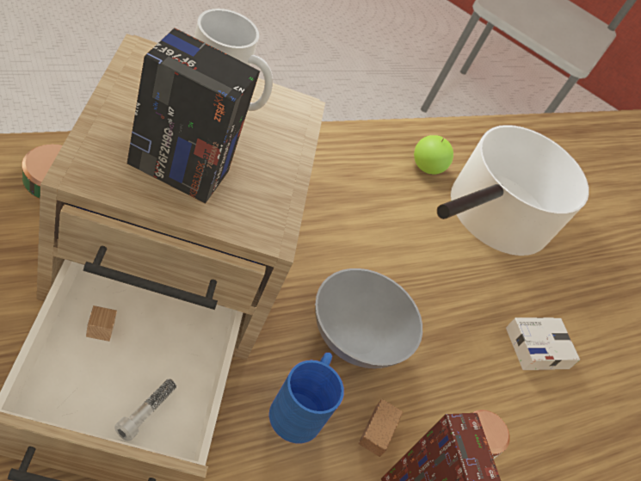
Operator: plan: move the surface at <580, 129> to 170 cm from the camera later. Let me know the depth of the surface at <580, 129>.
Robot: 153.9 cm
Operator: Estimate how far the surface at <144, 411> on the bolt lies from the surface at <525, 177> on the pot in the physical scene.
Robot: 84 cm
